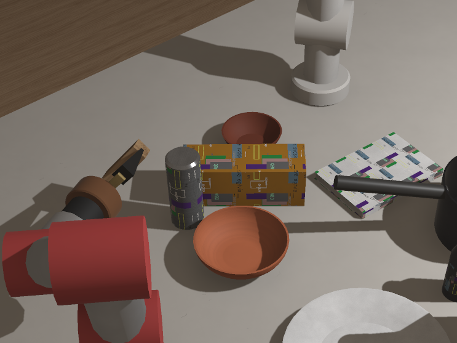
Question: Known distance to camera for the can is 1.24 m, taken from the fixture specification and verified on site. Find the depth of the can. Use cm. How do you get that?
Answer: Distance: about 124.0 cm (as stated)
There's nothing to calculate: the depth is 124.0 cm.
